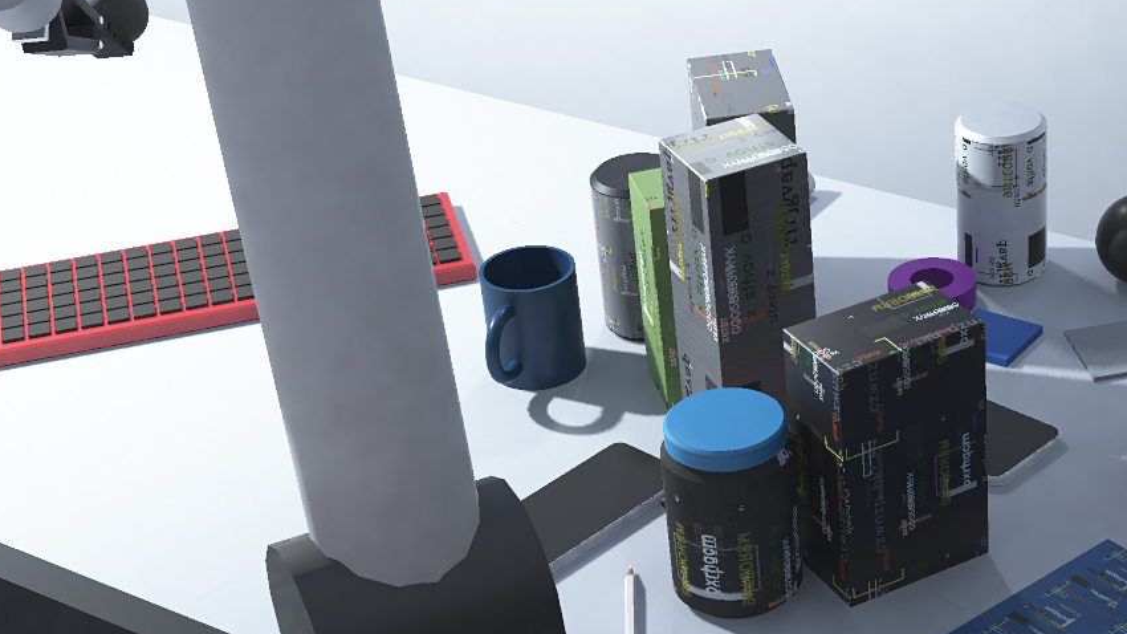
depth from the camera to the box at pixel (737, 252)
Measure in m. 1.56
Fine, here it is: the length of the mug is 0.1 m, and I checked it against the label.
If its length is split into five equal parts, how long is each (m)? 0.02
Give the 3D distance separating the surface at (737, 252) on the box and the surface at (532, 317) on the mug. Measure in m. 0.21
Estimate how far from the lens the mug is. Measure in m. 1.65
